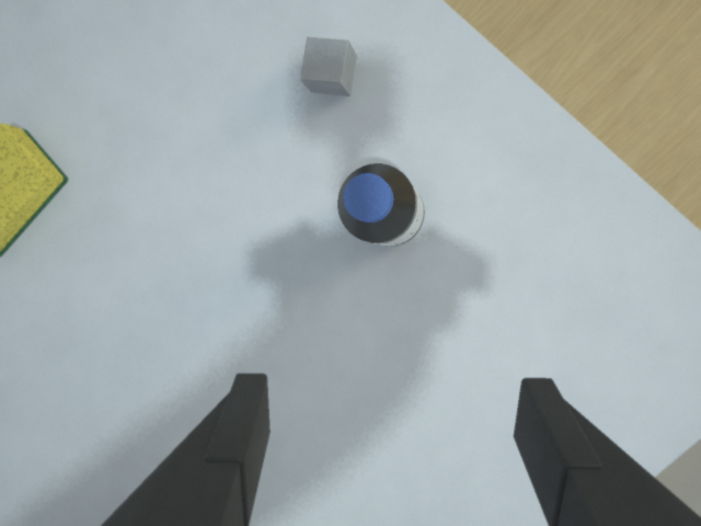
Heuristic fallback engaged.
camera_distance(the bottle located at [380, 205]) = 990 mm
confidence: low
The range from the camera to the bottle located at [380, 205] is 344 mm.
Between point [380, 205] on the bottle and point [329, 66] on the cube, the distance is 151 mm.
